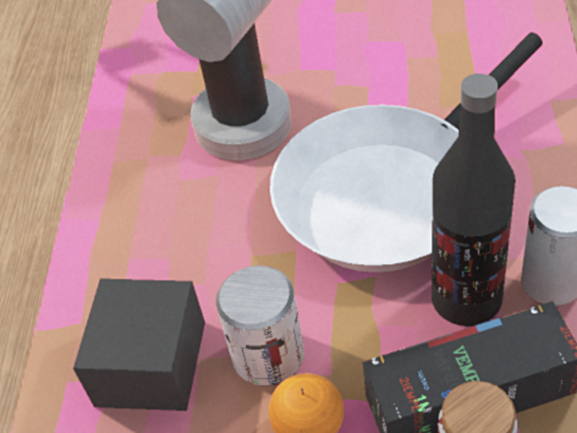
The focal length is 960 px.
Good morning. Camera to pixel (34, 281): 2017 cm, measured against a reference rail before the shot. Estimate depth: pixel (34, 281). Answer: That 2017 cm doesn't fit this picture. I'd estimate 2017 mm.
